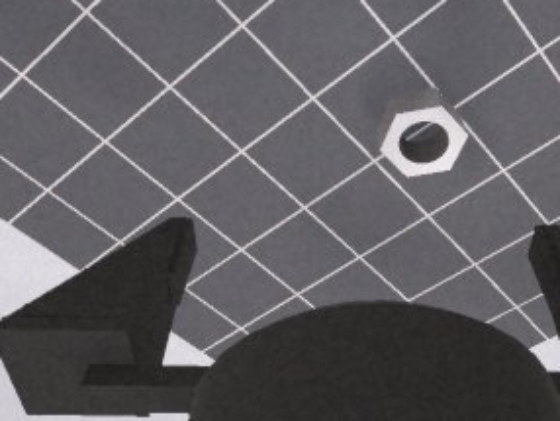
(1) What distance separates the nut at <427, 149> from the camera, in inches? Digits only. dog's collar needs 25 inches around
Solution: 7.3
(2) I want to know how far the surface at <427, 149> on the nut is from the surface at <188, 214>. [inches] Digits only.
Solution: 3.8
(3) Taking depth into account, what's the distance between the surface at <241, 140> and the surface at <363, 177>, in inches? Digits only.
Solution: 1.9
